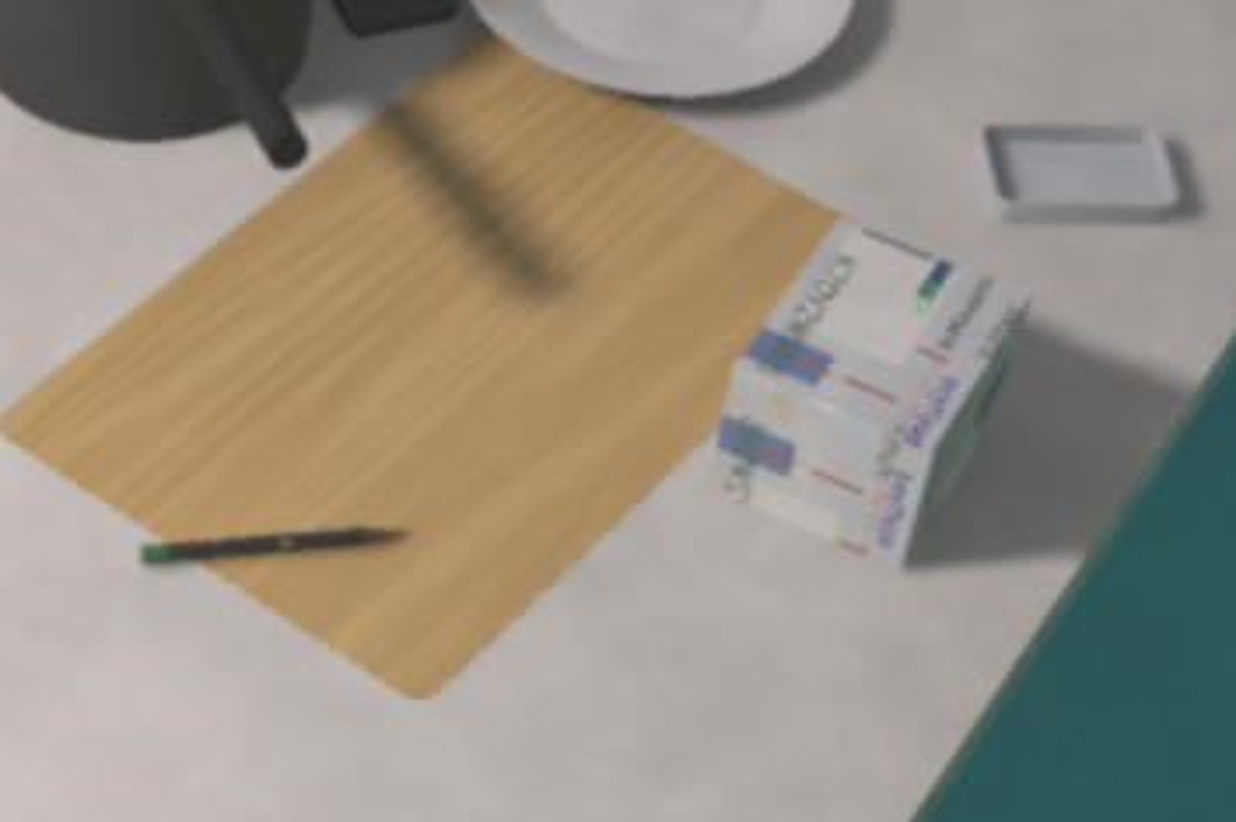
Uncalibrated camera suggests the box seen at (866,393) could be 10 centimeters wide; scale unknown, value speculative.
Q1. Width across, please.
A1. 13 centimeters

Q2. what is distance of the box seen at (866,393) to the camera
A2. 174 centimeters

